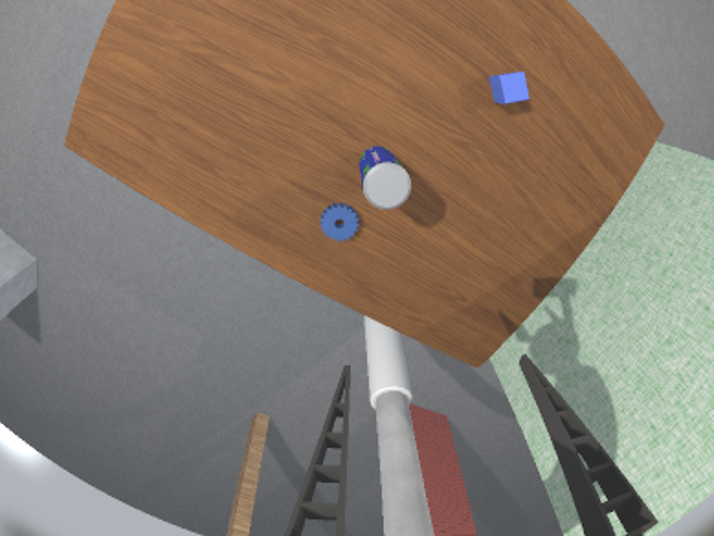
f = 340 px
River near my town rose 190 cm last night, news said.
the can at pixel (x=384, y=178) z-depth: 35.7 cm
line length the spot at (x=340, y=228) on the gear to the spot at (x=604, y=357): 52.8 cm
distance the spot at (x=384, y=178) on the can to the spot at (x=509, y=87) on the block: 23.4 cm
